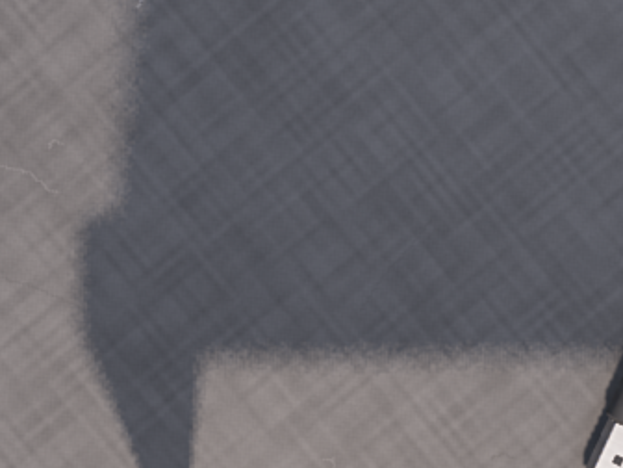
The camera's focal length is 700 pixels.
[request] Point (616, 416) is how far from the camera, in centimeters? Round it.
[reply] Roughly 12 cm
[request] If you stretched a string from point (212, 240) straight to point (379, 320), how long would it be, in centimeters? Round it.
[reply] Roughly 3 cm
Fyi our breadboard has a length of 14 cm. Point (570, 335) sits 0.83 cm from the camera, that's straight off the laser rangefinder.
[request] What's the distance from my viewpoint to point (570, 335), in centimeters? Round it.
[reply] About 13 cm, going by the photo. Is 0.83 cm a typo?
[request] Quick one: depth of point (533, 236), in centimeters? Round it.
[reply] Roughly 13 cm
